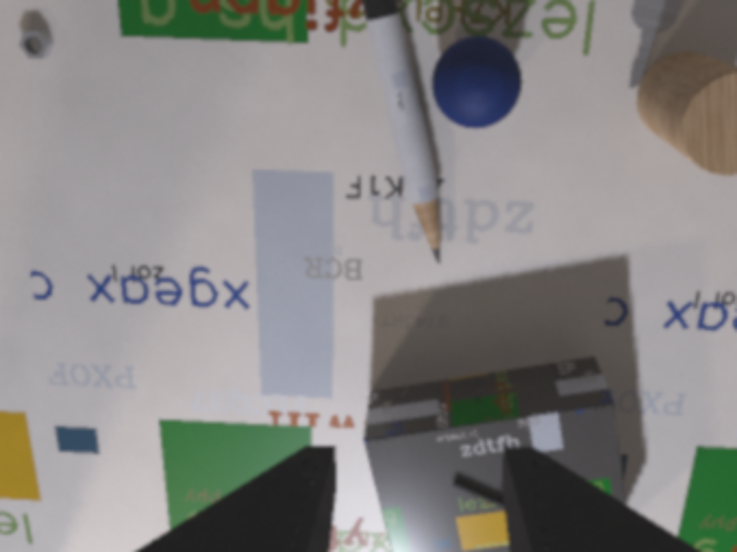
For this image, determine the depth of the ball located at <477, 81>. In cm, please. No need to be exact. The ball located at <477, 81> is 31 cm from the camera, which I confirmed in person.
31 cm.

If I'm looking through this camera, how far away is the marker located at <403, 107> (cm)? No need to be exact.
Around 34 cm.

